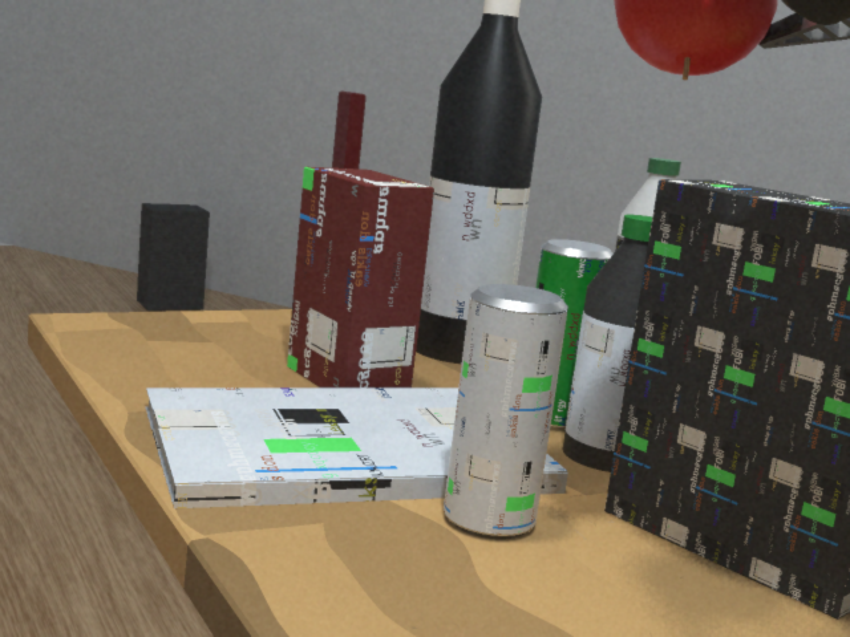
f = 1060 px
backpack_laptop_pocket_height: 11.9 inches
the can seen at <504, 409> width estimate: 2 inches.
